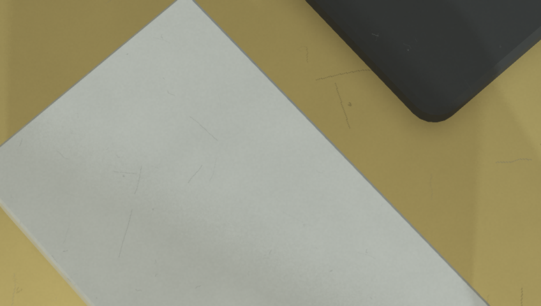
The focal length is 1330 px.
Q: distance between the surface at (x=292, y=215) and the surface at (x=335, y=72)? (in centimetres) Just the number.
8.5

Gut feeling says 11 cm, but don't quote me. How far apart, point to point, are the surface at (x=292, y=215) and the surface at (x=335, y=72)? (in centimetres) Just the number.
8.5

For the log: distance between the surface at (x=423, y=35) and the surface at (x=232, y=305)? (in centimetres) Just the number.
12.4

